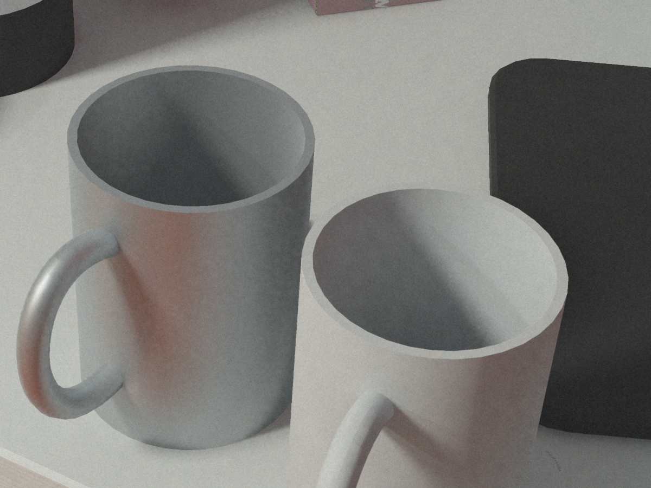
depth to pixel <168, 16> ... 715 millimetres
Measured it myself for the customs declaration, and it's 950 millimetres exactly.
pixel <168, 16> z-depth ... 950 millimetres
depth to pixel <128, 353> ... 653 millimetres
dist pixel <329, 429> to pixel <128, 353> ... 121 millimetres
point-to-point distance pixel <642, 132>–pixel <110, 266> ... 362 millimetres
